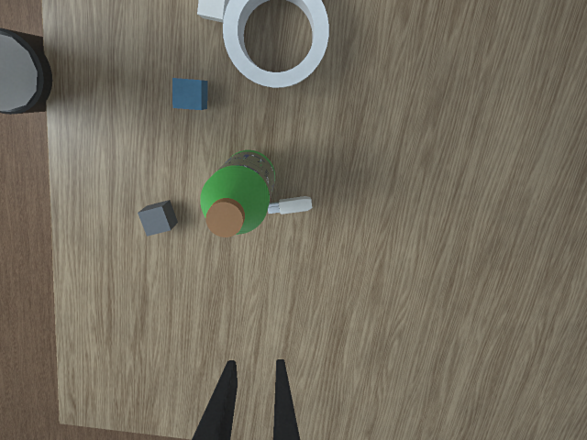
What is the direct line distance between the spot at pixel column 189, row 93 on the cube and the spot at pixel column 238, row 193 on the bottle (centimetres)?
16 centimetres

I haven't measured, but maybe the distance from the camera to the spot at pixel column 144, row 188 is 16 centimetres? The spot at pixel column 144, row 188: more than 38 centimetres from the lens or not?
yes

